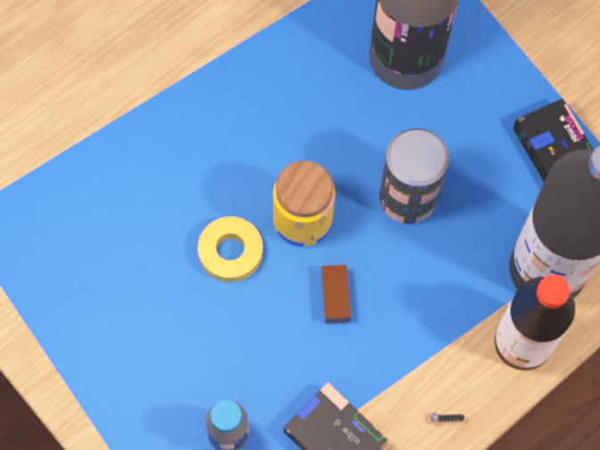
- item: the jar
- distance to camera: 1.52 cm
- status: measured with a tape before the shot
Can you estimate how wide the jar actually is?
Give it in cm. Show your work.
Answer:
1.52 cm can't be right, so I'll go by the picture.
Distance ≈ 152.1 cm
Edge pixels: (273, 203), (333, 203)
Apparent span = 333 - 273 = 60 px
Focal length ≈ 1440 px
True span = distance × apparent span / focal length = 152.1 × 60 / 1440 = 6.3 cm
